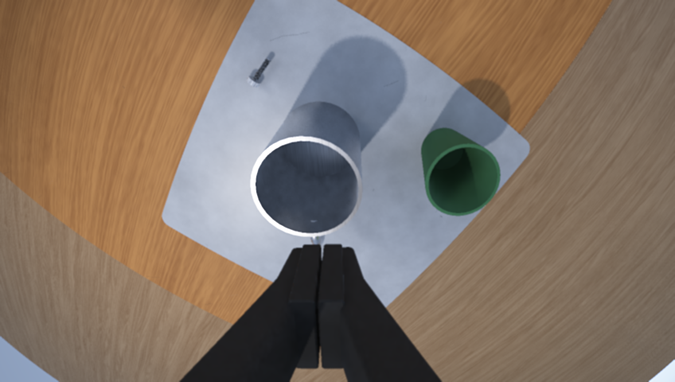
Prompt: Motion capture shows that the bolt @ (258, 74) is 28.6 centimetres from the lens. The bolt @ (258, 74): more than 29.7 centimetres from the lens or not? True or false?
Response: false

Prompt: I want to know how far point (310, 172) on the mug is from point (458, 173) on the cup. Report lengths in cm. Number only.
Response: 14.7

